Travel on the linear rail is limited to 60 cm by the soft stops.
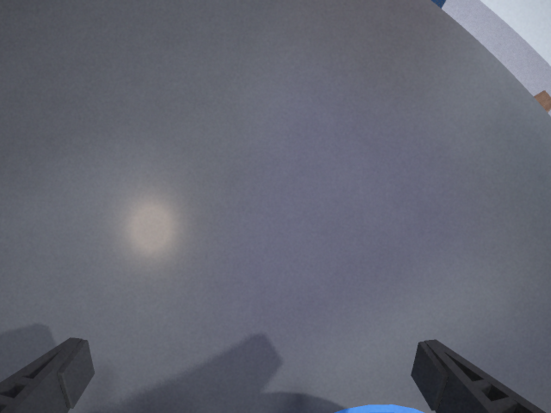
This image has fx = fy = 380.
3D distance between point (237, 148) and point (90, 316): 11.7 cm
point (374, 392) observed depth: 15.6 cm
